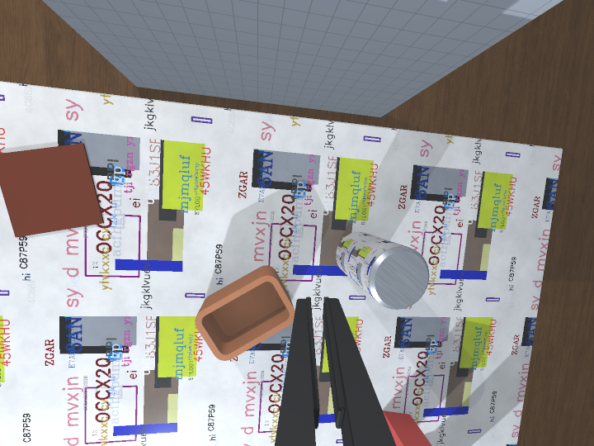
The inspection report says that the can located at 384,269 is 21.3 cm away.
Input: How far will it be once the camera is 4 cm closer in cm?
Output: 17.3
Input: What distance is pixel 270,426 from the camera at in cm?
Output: 31.8
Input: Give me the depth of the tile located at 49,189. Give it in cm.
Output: 25.8
